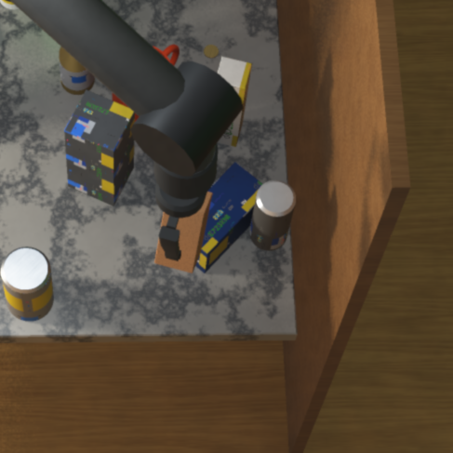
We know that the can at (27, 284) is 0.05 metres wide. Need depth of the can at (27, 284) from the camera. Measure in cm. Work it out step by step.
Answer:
Real size ~ 5.0 cm (given)
Endpoints: (3, 288), (51, 280)
Size in the image = sqrt((51 - 3)**2 + (288 - 280)**2) = 49 px
Focal length ~ 1640 px
Distance = focal length * real size / size in the image = 1640 * 5.0 / 49 = 167.3 cm
